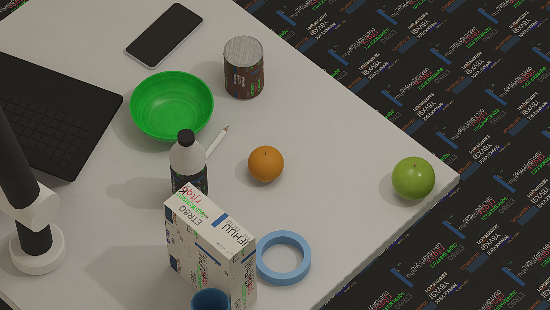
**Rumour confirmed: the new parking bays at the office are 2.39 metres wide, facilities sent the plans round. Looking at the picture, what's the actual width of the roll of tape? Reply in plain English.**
It's about 0.1 metres across.

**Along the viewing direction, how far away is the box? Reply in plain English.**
3 metres or so.

